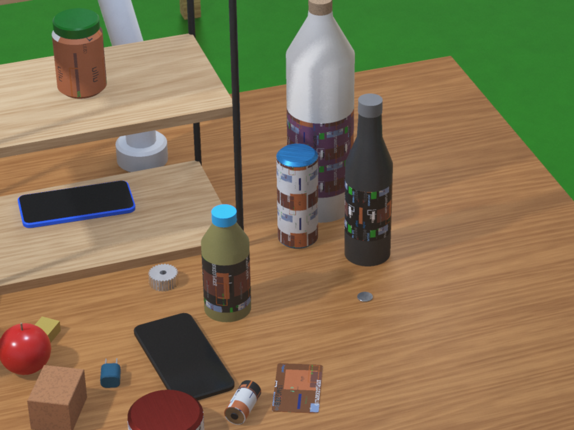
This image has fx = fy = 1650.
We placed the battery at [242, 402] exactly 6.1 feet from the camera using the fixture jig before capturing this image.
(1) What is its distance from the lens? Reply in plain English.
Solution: It's 6.1 feet away.
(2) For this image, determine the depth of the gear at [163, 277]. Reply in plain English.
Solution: That's 6.8 feet.
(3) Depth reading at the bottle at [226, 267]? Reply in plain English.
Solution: It's 6.5 feet away.
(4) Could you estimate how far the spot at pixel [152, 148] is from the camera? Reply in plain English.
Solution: 7.5 feet.
